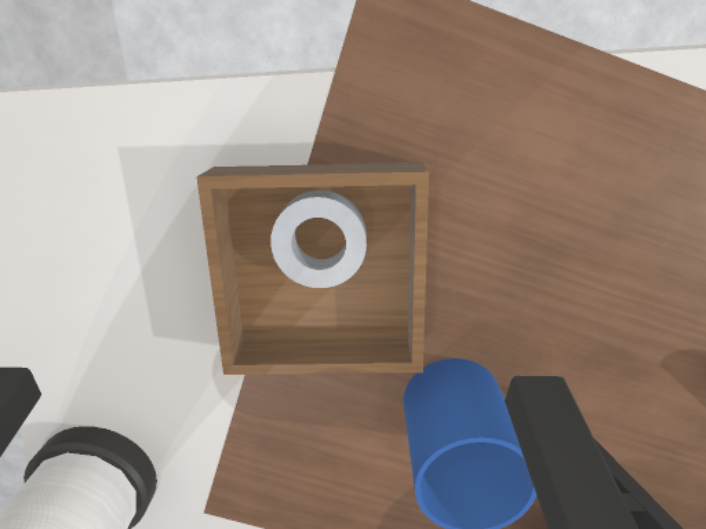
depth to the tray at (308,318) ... 12.6 inches
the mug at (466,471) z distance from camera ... 12.7 inches
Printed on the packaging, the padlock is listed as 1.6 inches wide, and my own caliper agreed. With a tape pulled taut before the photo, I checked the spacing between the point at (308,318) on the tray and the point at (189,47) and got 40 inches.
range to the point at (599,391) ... 13.4 inches
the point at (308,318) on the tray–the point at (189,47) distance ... 40 inches
